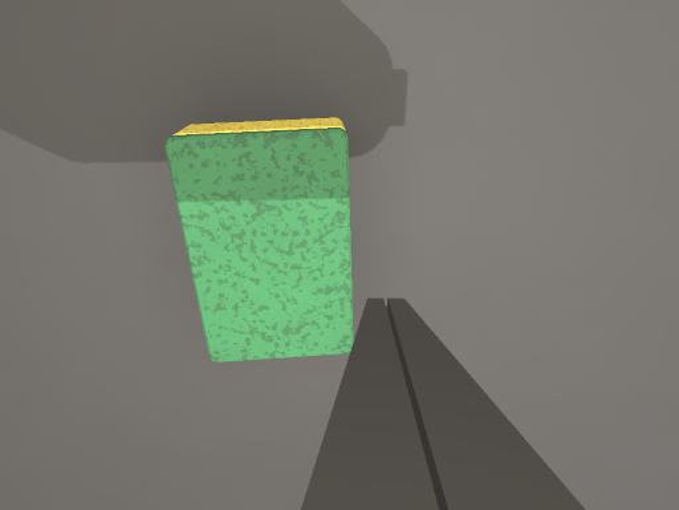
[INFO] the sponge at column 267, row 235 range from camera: 16.1cm
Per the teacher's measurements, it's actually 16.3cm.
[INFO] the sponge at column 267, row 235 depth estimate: 16.3cm
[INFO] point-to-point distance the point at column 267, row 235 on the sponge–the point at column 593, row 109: 14.5cm
